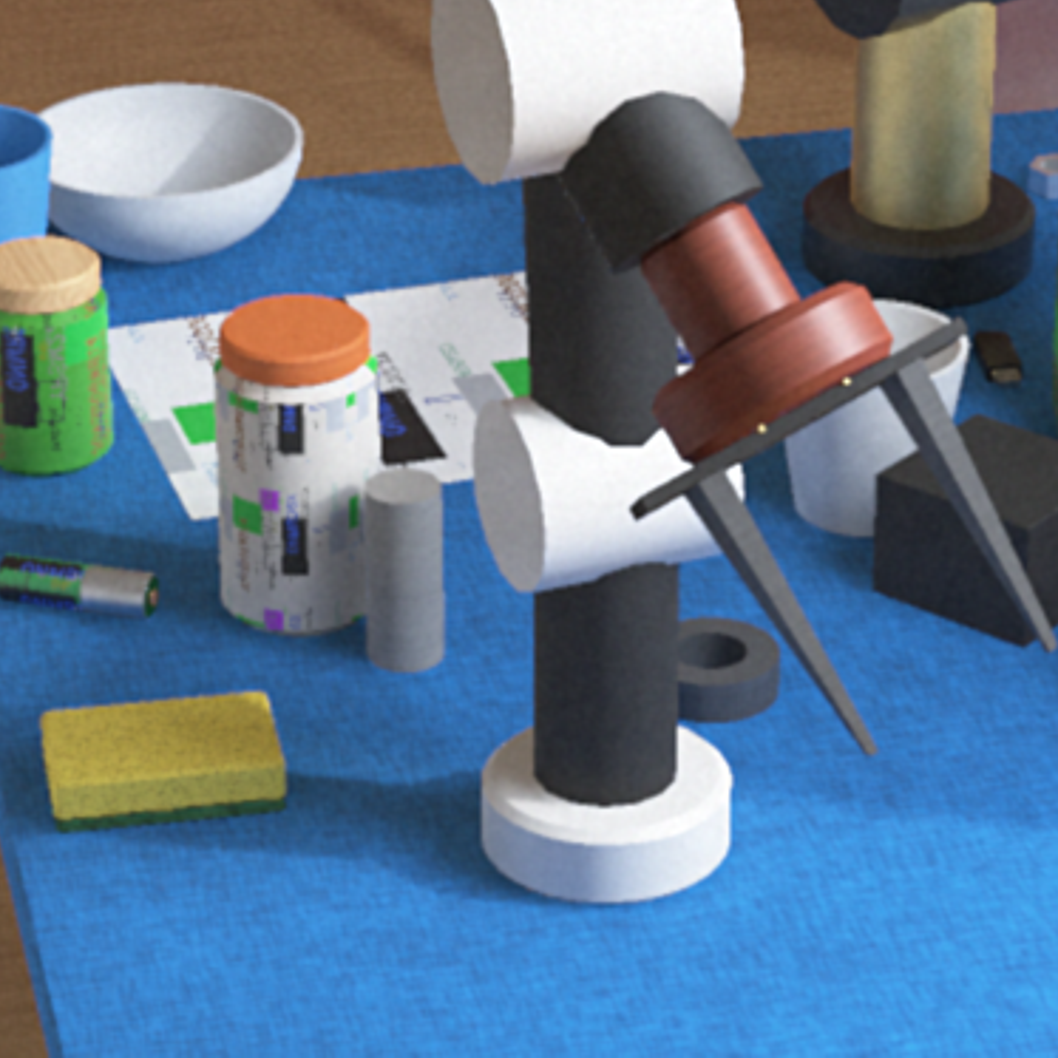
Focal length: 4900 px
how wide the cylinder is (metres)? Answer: approx. 0.03m
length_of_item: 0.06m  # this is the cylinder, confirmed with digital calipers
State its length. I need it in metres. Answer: 0.06m
